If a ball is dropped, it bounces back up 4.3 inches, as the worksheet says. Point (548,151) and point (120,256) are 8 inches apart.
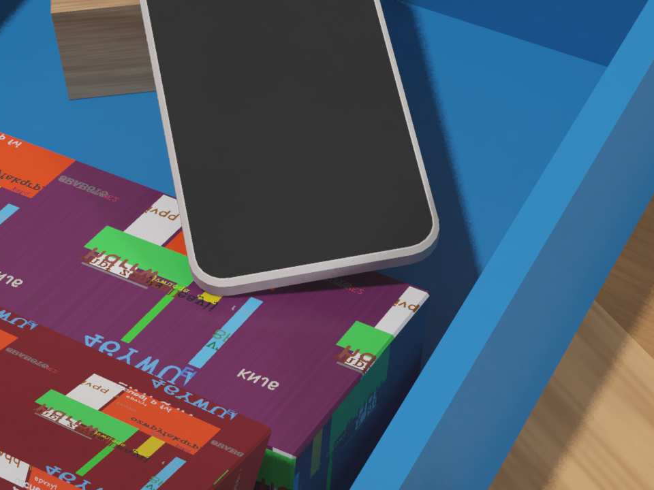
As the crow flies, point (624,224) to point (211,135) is 7 inches.
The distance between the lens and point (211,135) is 30 inches.
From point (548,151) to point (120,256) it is 8 inches.
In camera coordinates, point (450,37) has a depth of 36 inches.
